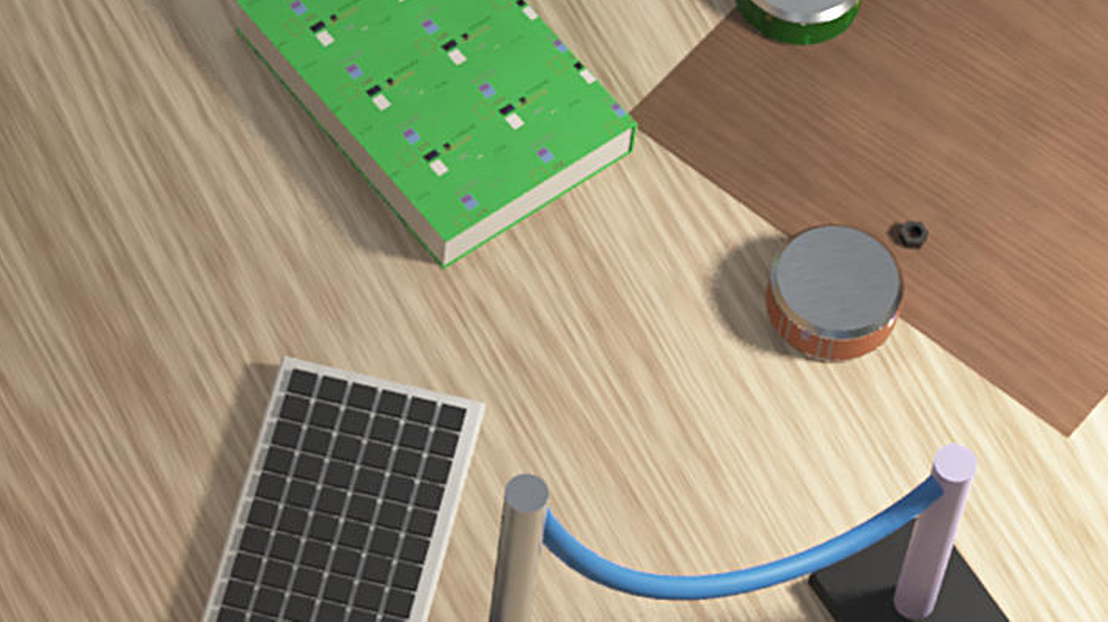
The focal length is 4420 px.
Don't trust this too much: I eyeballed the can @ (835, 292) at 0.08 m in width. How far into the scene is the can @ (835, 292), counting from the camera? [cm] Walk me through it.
Real size: about 8.4 cm
Opposite edges: (770, 276), (900, 308)
Size in the image = sqrt((900 - 770)^2 + (308 - 276)^2) = 134 px
Distance from the camera = focal length * real size / size in the image = 4420 * 8.4 / 134 = 277.1 cm
